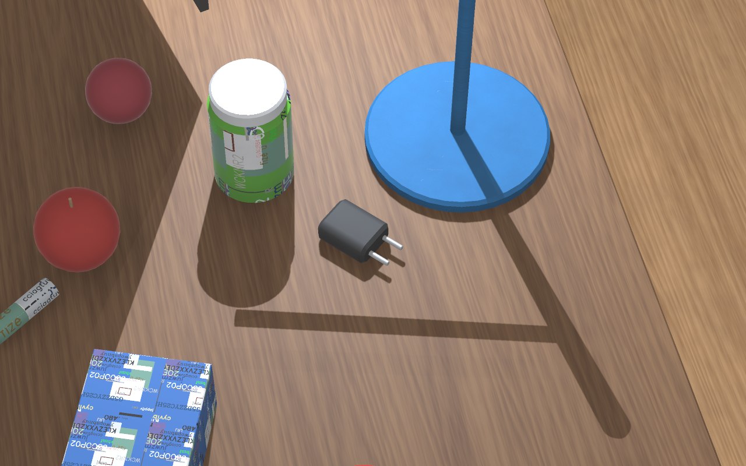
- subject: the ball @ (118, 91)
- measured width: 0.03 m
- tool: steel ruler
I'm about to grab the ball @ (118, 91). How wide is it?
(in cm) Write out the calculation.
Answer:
Physical size ≈ 3.0 cm, as given
No estimate is needed, so the answer is 3.0 cm.
